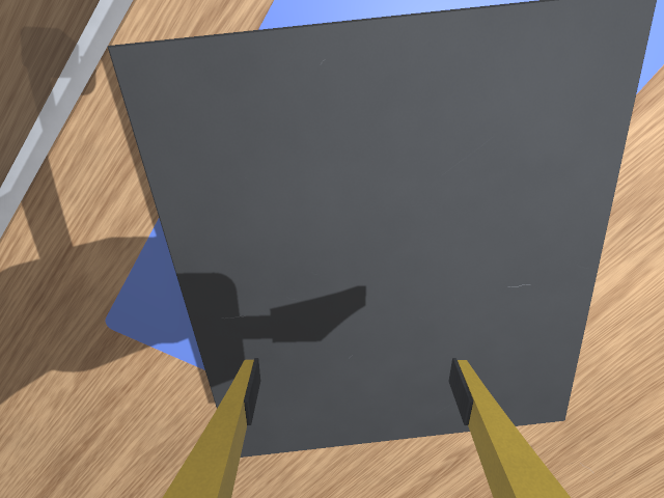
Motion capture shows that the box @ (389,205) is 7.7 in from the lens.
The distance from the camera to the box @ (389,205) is 7.7 in.
